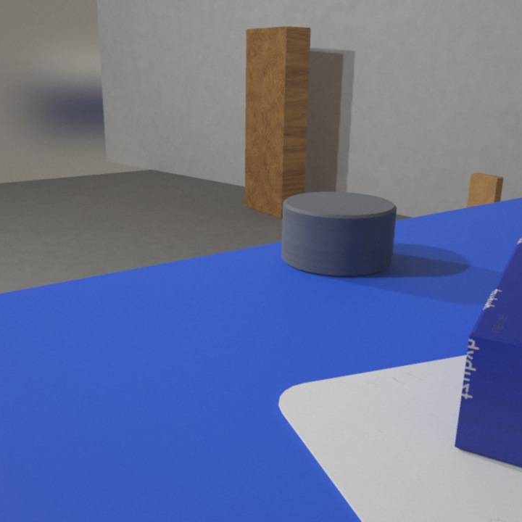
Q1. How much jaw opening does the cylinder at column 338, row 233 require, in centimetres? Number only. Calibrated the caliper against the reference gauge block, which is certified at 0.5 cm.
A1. 4.4

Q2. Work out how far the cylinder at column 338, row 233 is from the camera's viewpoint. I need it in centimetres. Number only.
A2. 22.8

